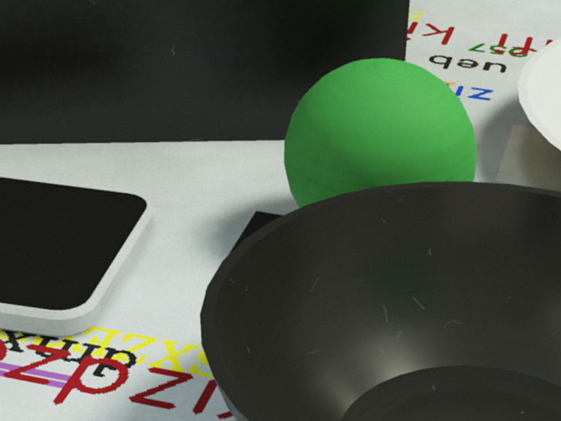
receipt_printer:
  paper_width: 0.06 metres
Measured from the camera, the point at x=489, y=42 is 0.557 metres away.
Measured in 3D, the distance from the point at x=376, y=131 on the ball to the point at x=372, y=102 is 0.009 metres.
